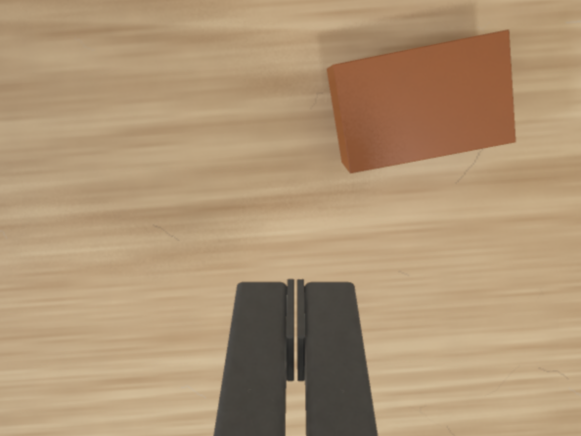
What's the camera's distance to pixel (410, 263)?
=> roughly 7.7 inches
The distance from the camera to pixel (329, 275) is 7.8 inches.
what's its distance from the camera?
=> 7.8 inches
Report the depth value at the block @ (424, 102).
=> roughly 6 inches
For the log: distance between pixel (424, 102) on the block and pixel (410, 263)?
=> roughly 2.9 inches
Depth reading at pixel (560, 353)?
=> roughly 8.2 inches
